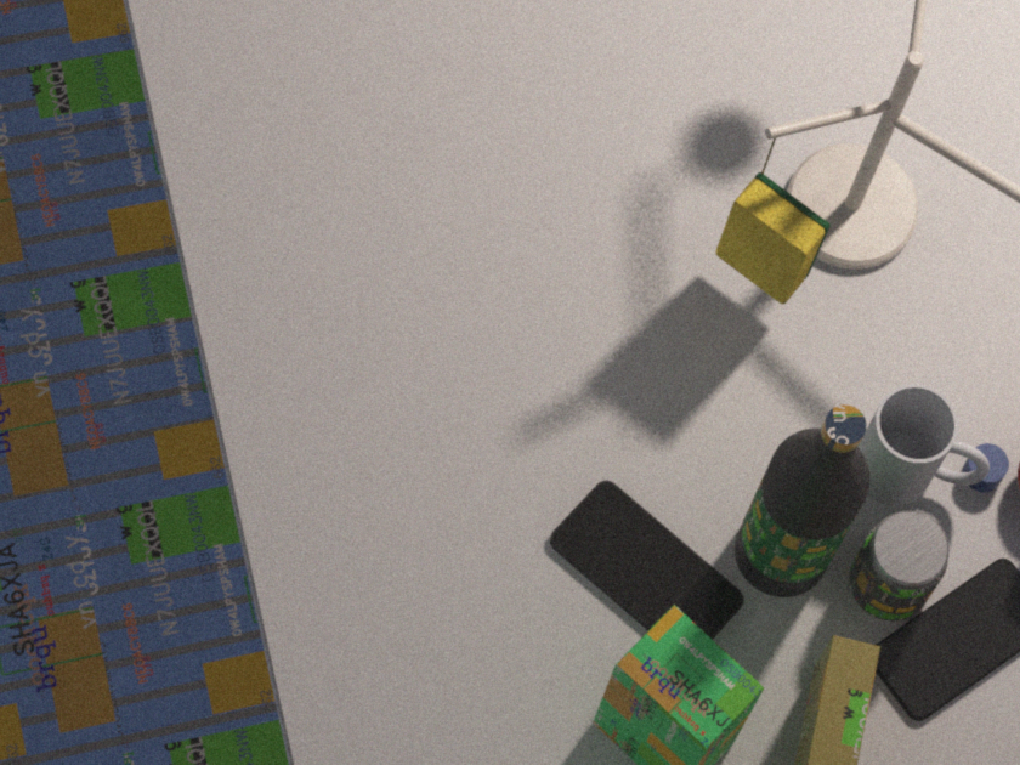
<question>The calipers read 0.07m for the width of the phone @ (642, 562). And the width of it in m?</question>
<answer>From what you told me, 0.07m.</answer>
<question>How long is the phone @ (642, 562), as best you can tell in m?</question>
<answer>It's 0.15m long.</answer>
